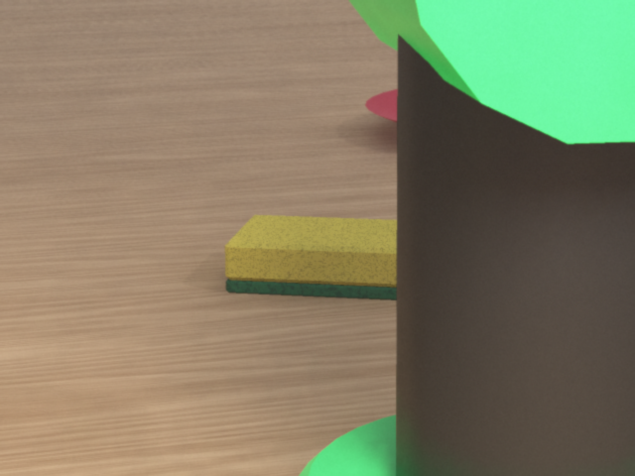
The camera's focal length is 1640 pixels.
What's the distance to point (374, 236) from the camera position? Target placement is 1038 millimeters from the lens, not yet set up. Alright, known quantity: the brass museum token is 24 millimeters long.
760 millimeters
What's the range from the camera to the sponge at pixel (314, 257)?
744 millimeters
